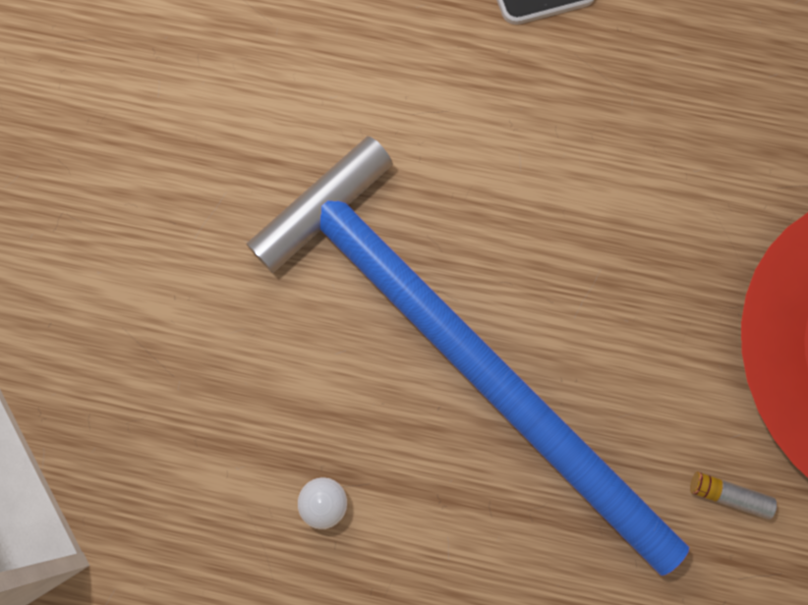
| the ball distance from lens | 51.1 cm |
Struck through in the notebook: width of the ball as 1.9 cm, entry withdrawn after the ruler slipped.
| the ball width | 2.9 cm |
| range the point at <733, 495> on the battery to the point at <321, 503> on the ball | 25.5 cm |
